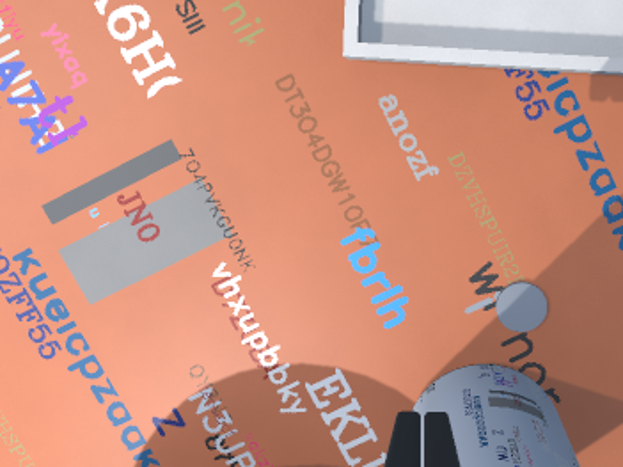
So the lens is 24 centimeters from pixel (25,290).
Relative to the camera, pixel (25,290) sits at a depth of 24 centimeters.
